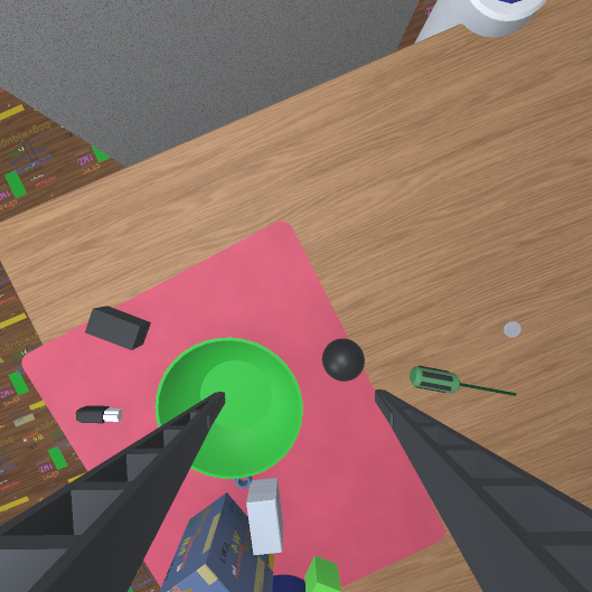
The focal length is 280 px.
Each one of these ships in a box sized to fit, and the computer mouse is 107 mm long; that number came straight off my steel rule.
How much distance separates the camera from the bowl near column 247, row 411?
306 mm
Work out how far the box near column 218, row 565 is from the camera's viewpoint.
248 mm
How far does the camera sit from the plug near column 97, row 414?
295 mm
